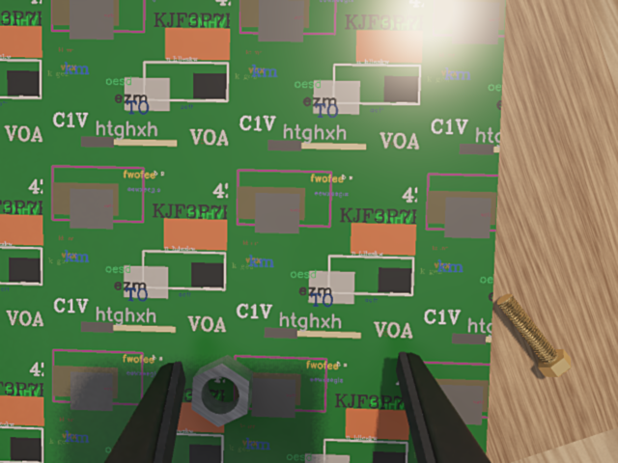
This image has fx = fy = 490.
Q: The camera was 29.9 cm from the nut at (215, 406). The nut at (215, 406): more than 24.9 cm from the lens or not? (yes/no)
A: yes
